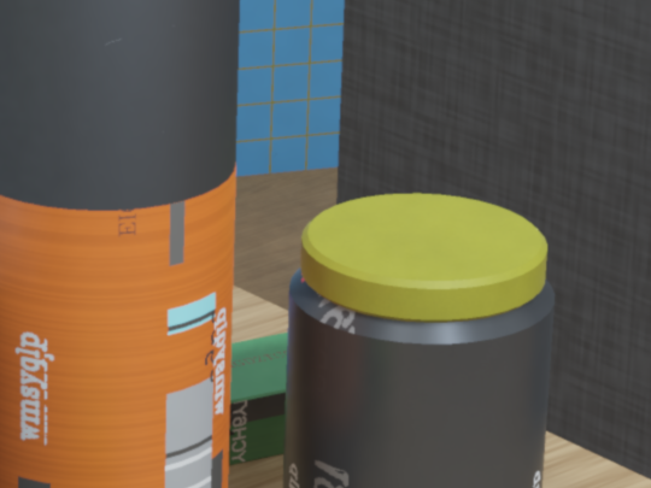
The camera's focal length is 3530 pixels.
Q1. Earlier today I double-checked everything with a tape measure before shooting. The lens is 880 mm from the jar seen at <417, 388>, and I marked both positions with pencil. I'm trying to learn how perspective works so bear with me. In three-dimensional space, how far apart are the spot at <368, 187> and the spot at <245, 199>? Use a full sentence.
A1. A straight line from the spot at <368, 187> to the spot at <245, 199> would be 1484 mm long.

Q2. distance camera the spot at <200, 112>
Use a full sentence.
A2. Seen from the camera, the spot at <200, 112> lies at a depth of 824 mm.

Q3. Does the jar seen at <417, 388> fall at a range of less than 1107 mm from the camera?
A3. Yes

